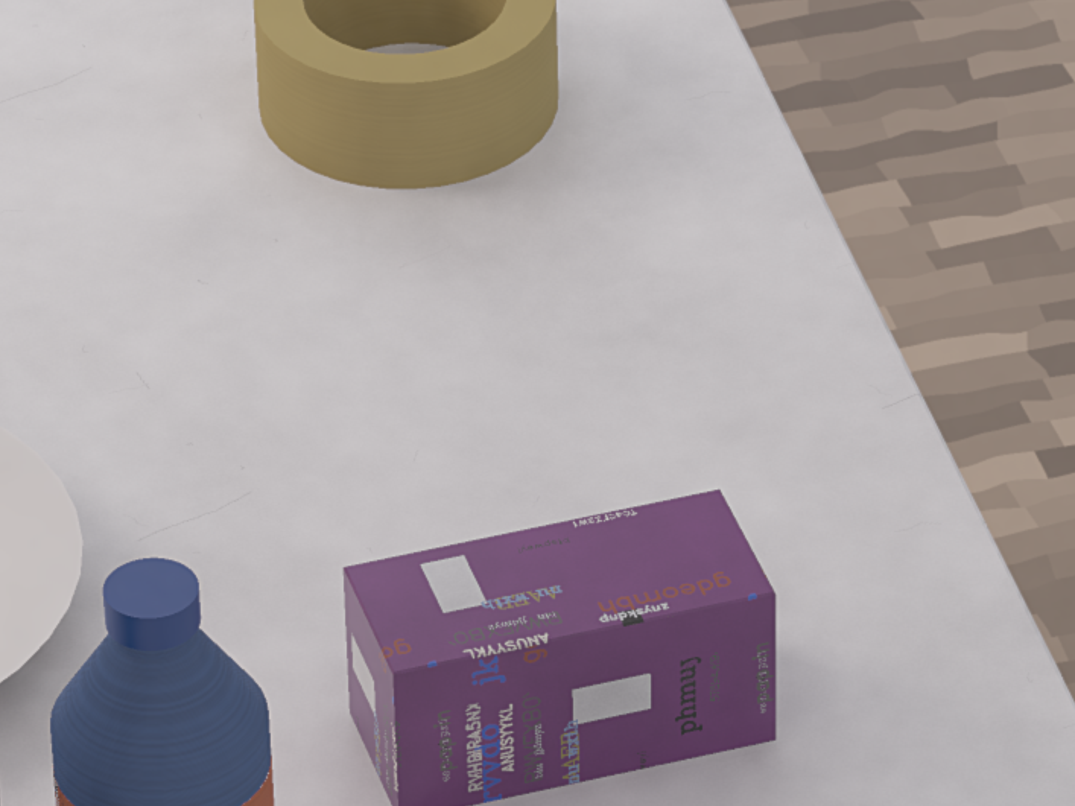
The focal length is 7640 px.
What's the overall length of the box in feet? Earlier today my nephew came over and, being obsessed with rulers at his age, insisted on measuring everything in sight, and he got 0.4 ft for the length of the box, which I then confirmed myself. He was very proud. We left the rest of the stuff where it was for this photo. 0.4 ft
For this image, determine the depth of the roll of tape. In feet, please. approximately 7.5 ft
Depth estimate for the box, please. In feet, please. approximately 6.8 ft
